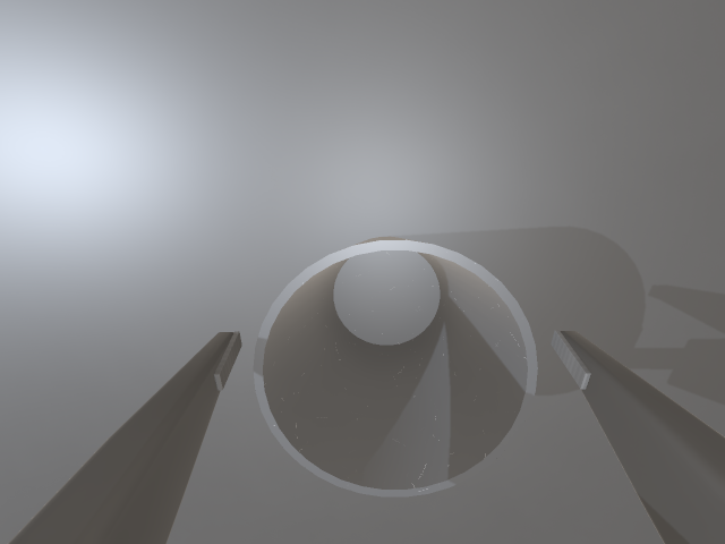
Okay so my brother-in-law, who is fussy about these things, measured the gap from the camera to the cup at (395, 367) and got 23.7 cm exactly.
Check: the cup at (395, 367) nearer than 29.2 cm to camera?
Yes
